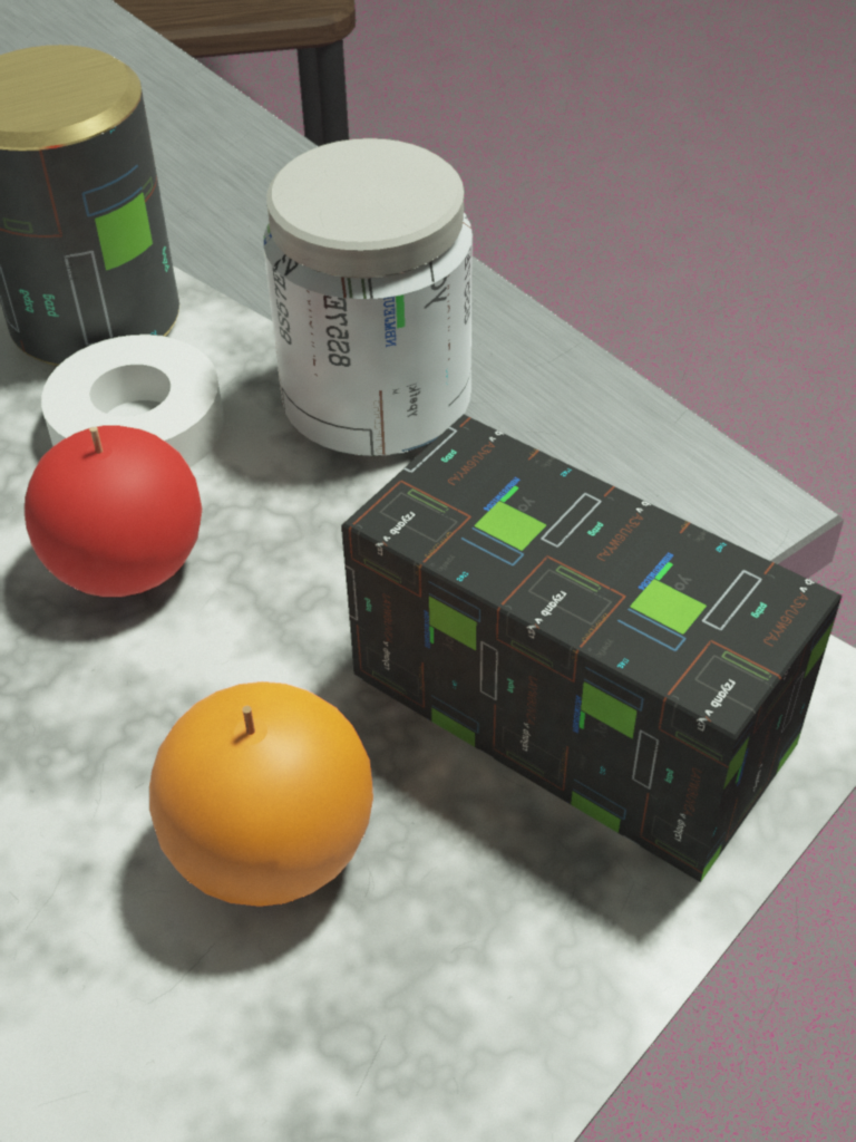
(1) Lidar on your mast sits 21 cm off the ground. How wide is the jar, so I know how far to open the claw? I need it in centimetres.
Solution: approx. 7.4 cm
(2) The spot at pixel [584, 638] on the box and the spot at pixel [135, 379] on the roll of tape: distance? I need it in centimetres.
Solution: approx. 26 cm
